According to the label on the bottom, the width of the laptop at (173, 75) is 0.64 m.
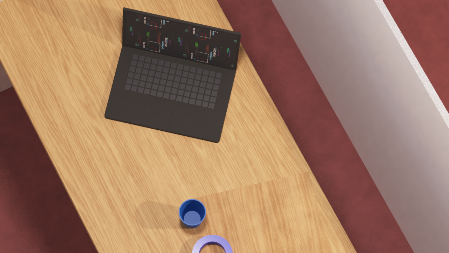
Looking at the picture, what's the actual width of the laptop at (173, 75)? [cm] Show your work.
Actual size = 64.0 cm (given)
There's nothing to calculate: the width is 64.0 cm.
